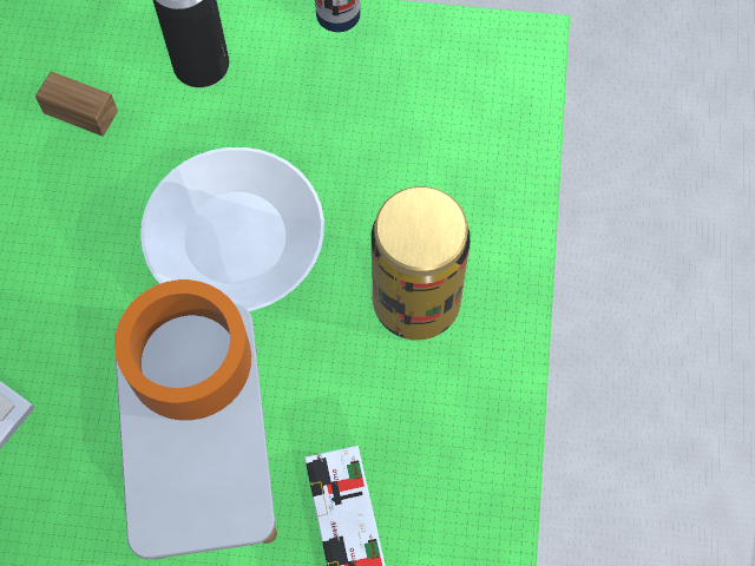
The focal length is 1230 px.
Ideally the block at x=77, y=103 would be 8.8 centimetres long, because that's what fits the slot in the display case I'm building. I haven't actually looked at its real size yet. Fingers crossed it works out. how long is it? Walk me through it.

Distance ≈ 111.8 cm
Endpoints: (40, 89), (113, 117)
Span in the image = √((113 − 40)² + (117 − 89)²) = 78 px
True span = distance × span in the image ÷ focal length = 111.8 × 78 ÷ 1230 = 7.1 cm
